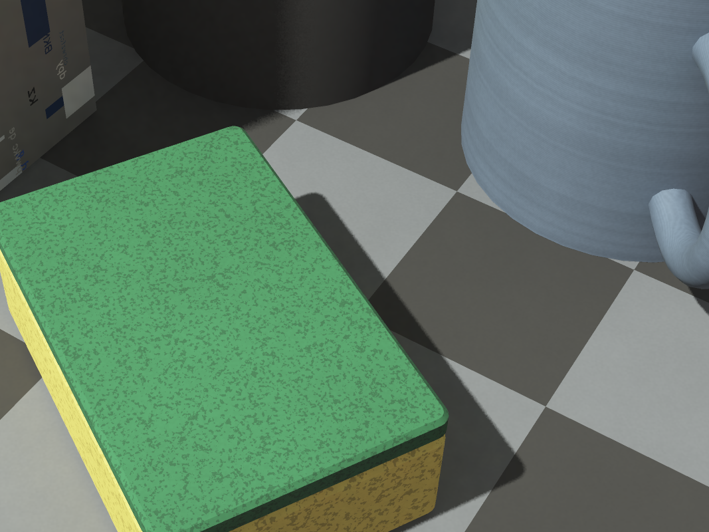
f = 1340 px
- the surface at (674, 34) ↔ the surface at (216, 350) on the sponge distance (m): 0.111
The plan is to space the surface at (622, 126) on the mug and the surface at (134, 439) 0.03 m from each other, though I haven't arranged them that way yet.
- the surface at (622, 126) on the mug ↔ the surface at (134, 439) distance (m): 0.126
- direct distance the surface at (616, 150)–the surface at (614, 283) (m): 0.035
